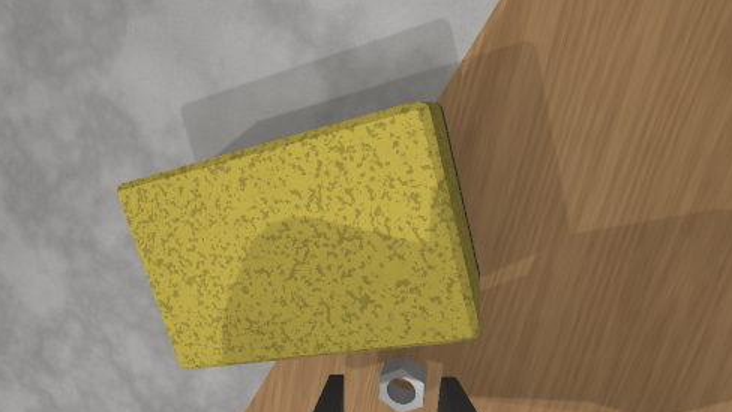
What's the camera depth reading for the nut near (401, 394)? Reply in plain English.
The distance between the lens and the nut near (401, 394) is 157 mm.
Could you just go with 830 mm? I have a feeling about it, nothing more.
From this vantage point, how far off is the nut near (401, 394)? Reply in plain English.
The range from the camera to the nut near (401, 394) is 157 mm.
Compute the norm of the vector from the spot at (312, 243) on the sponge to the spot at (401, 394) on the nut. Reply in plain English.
As the crow flies, the spot at (312, 243) on the sponge to the spot at (401, 394) on the nut is 81 mm.
